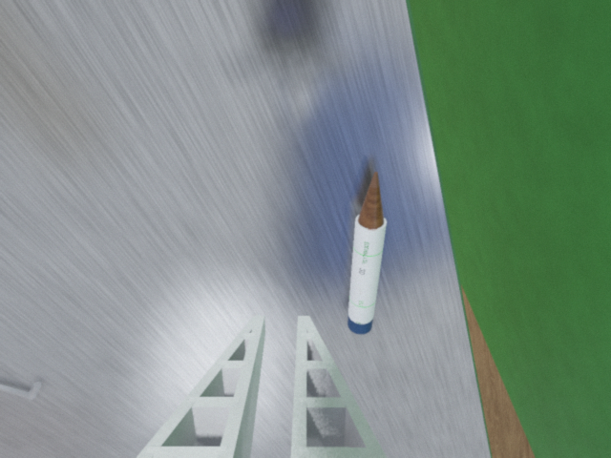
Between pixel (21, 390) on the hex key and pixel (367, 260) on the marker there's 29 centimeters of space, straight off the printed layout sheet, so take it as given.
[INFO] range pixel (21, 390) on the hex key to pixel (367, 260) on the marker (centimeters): 29
